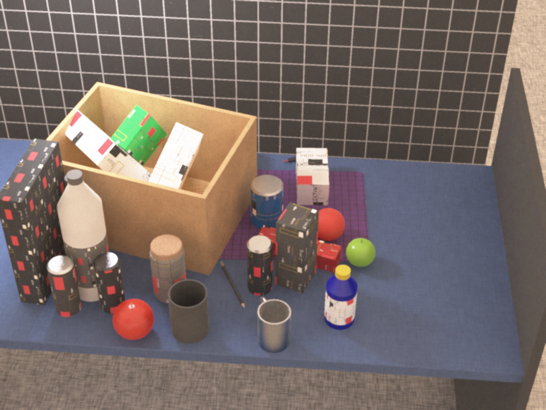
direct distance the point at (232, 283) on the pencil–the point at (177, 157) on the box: 29 cm
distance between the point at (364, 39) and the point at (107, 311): 94 cm
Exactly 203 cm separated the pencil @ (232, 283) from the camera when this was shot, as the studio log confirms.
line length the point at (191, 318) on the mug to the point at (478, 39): 103 cm
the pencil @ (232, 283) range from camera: 203 cm
